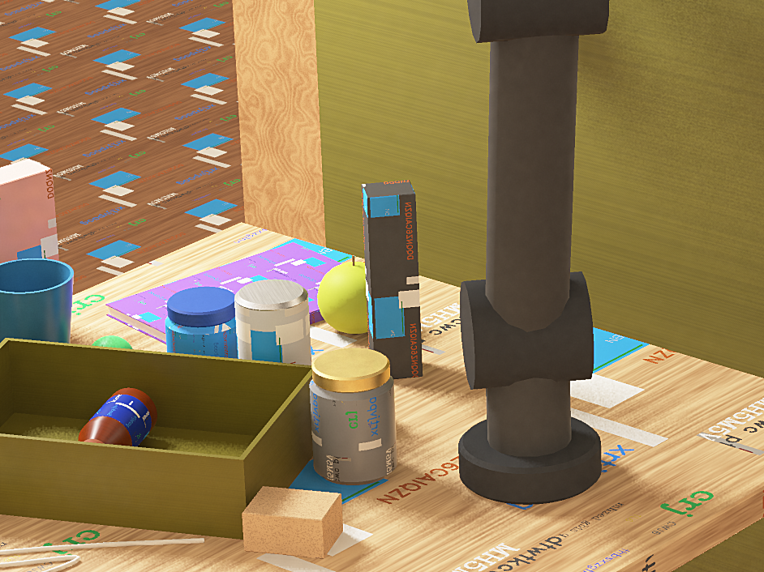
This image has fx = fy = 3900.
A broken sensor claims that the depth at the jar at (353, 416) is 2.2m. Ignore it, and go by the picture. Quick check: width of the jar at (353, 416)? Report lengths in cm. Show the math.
Depth ≈ 338.7 cm
Edge pixels: (312, 418), (394, 414)
Size in the image = √((394 − 312)² + (418 − 414)²) = 82 px
Physical size = depth × size in the image / focal length = 338.7 × 82 / 3900 = 7.1 cm
